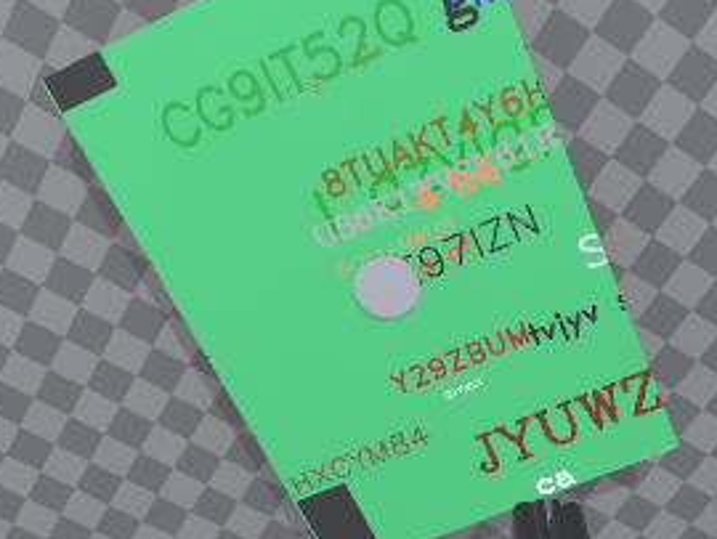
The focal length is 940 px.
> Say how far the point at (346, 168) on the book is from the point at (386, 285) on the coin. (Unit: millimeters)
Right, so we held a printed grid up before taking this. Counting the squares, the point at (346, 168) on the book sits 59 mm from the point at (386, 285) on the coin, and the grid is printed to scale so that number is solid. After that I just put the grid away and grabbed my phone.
59 mm
